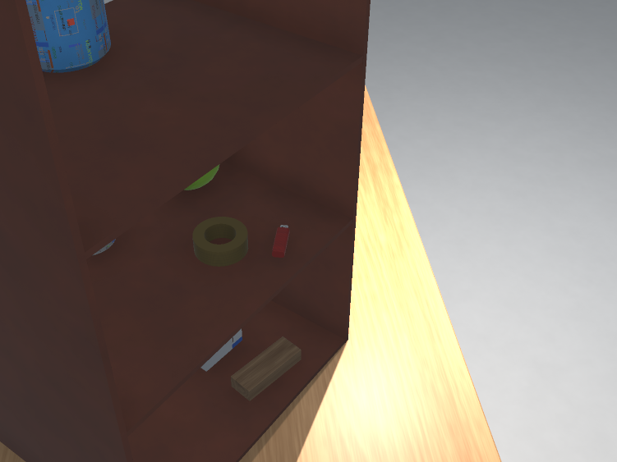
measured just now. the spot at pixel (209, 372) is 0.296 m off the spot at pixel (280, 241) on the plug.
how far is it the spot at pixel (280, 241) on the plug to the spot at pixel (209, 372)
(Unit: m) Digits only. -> 0.296
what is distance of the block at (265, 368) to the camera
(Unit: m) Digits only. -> 1.197
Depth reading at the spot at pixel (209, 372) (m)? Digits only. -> 1.223
